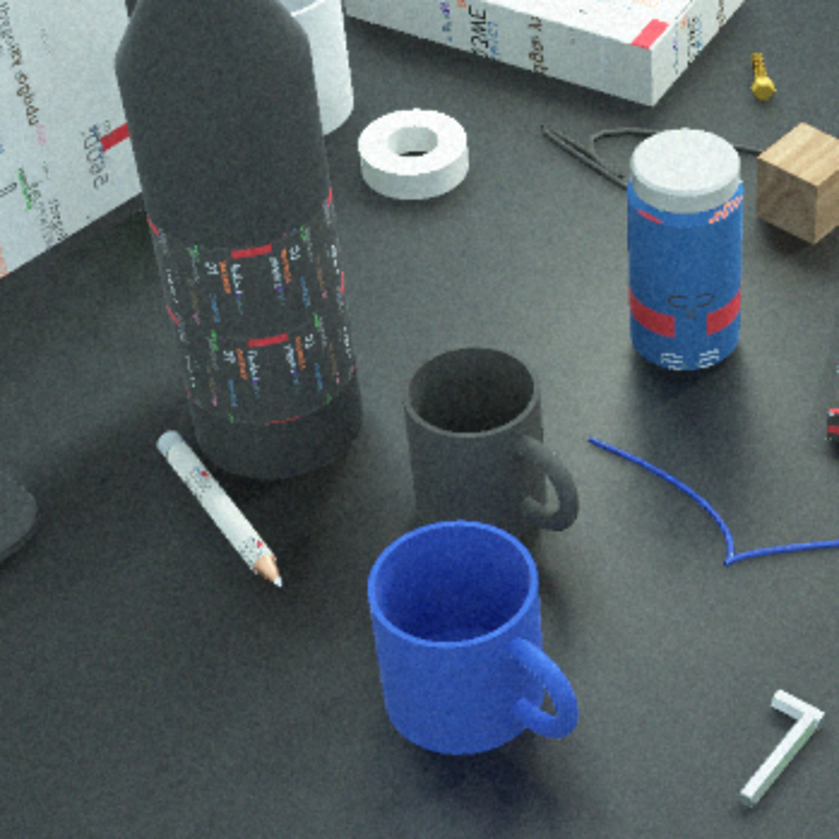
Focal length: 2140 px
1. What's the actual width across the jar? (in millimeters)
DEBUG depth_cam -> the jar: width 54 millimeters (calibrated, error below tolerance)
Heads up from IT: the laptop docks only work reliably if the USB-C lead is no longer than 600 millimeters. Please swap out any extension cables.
54 millimeters
